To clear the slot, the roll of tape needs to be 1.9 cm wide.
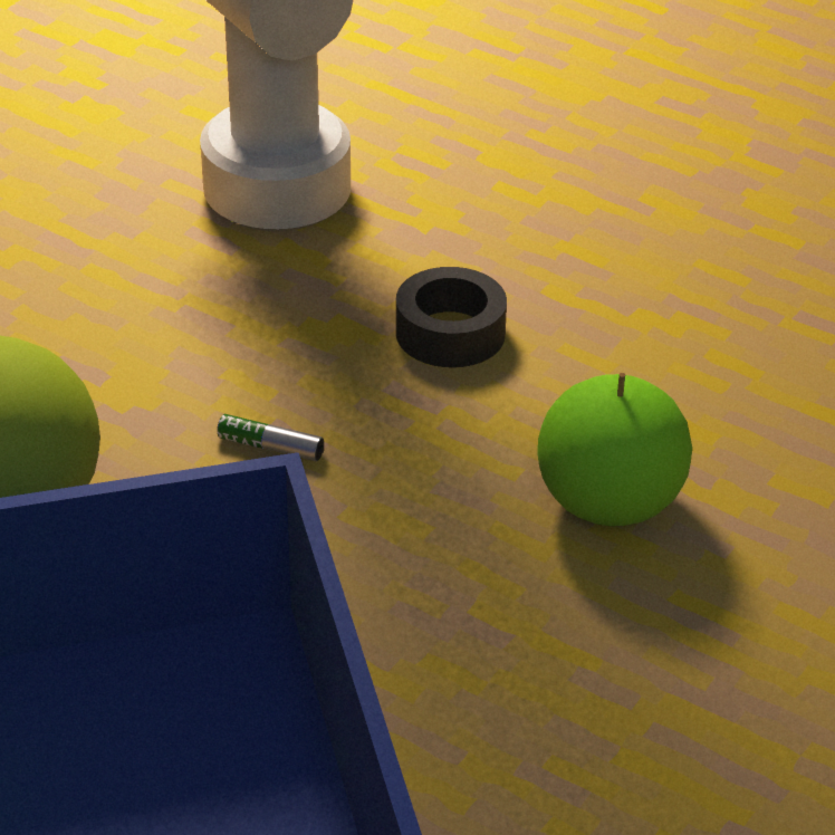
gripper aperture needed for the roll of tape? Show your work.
Distance: about 90.9 cm
Edges: (395, 317), (506, 317)
Size in the image = 506 - 395 = 111 px
Focal length: about 2080 px
Actual size = distance * size in the image / focal length = 90.9 * 111 / 2080 = 4.9 cm
